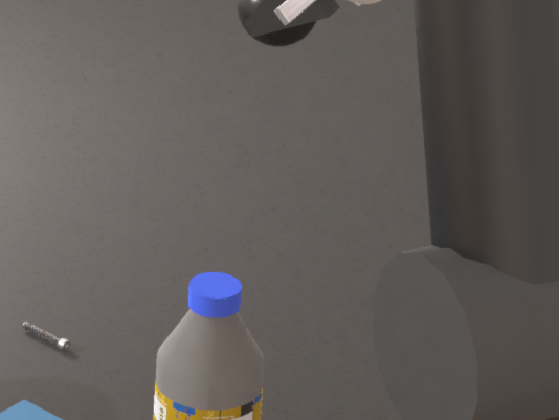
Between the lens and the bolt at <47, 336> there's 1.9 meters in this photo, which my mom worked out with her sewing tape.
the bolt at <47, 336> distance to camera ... 1.9 meters
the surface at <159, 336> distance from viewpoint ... 1.9 meters
